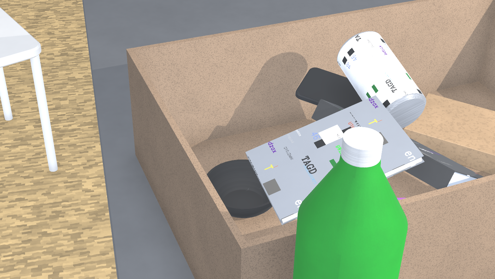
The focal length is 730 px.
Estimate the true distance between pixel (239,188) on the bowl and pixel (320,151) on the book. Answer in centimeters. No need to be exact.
17
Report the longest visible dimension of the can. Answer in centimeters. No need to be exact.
13
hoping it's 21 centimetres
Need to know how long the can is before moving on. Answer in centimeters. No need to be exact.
13
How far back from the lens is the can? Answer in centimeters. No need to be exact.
89
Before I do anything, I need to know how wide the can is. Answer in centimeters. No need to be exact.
6
